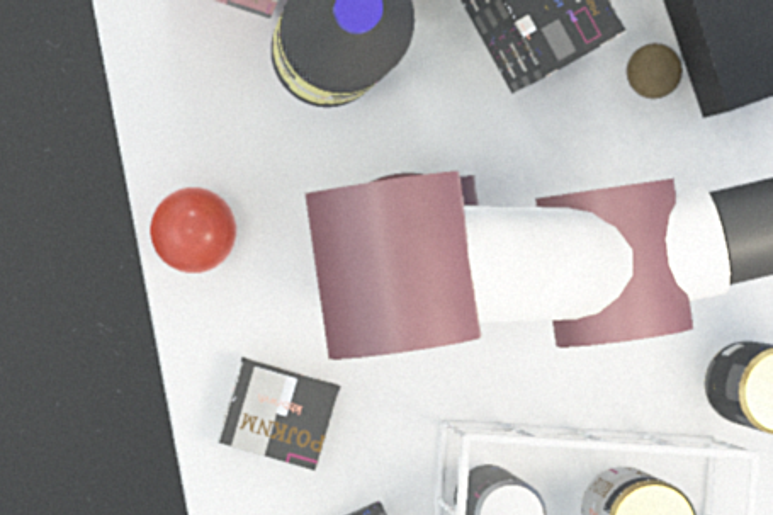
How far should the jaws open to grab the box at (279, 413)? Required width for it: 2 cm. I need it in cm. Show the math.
Distance from the camera ≈ 178.0 cm
Opposite edges: (230, 399), (327, 427)
Size in pixels = √((327 − 230)² + (427 − 399)²) = 101 px
Focal length ≈ 2320 px
True size = distance from the camera × size in pixels / focal length = 178.0 × 101 / 2320 = 7.7 cm
